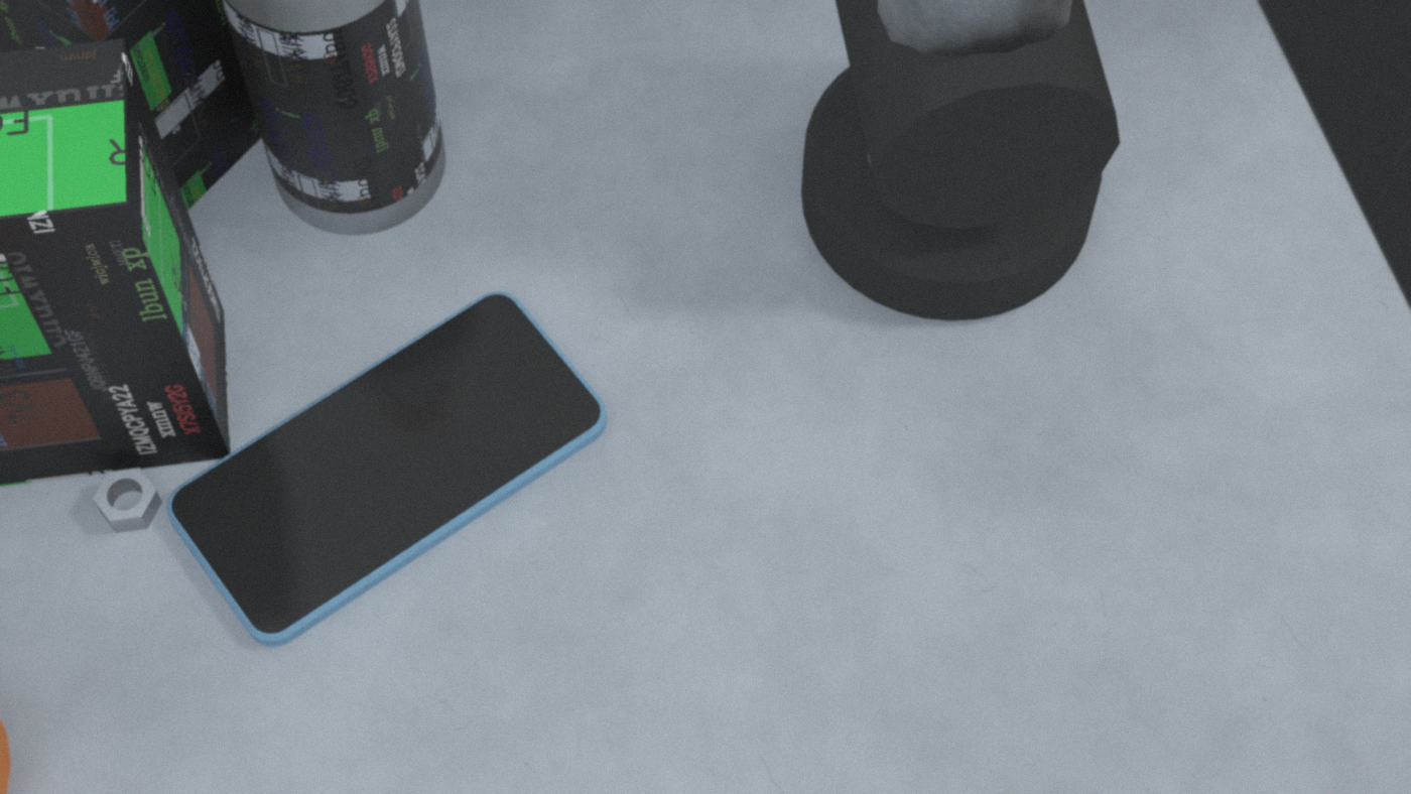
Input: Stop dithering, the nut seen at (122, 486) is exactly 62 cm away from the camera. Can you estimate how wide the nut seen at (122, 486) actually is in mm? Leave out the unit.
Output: 15
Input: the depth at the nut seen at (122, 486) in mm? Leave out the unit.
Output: 620
